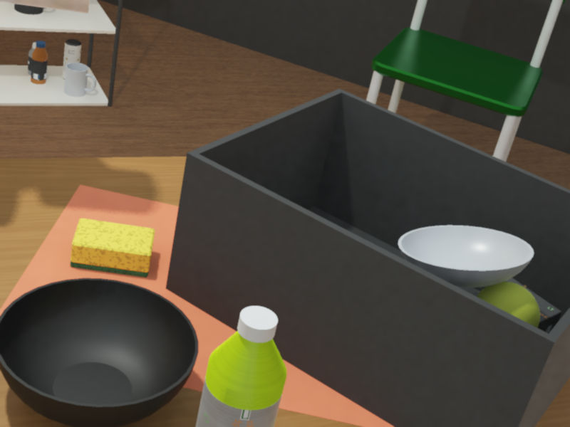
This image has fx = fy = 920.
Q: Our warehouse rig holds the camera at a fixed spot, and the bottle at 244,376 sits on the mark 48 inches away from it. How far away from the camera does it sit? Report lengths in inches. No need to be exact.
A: 48 inches.
